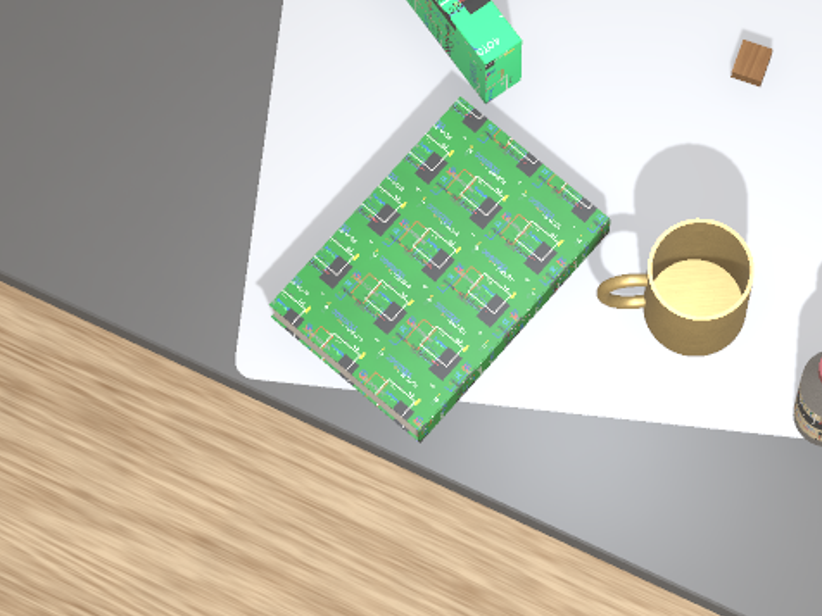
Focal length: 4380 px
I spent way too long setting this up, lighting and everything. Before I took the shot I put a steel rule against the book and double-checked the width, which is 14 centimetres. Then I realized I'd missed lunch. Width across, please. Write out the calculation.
True size ≈ 14.0 cm (from the question)
There's nothing to calculate: the width is 14.0 cm.
